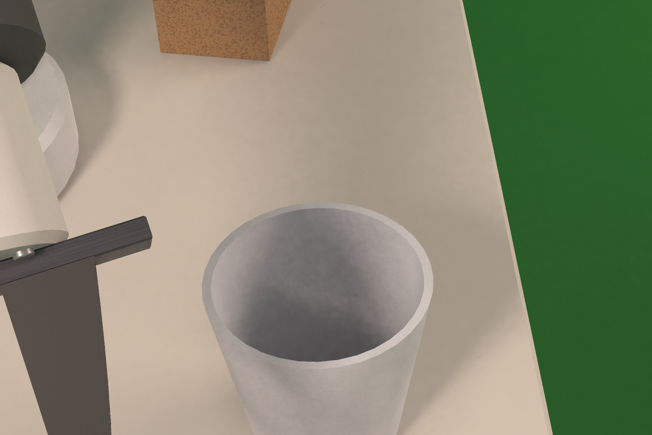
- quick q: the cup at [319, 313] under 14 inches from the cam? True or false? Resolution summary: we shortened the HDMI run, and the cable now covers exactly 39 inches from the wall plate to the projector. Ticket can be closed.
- false
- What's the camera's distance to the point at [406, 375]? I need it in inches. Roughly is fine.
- 17 inches
